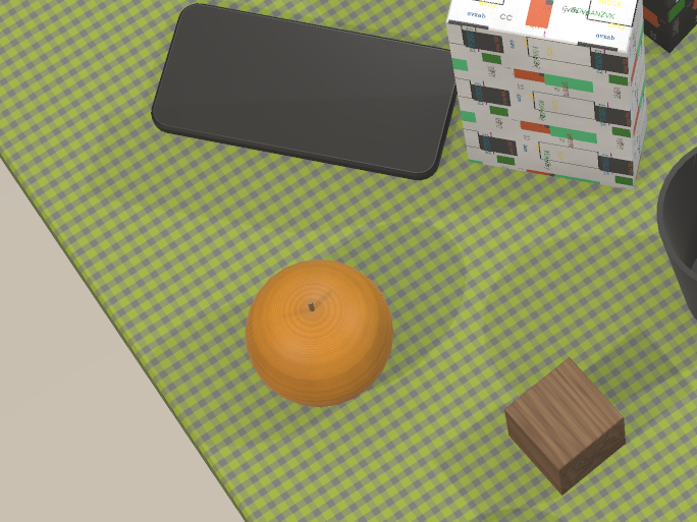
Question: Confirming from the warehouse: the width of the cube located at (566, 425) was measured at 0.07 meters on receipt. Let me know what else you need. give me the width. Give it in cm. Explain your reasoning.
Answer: Physical size ≈ 7.0 cm, as given
There's nothing to calculate: the width is 7.0 cm.
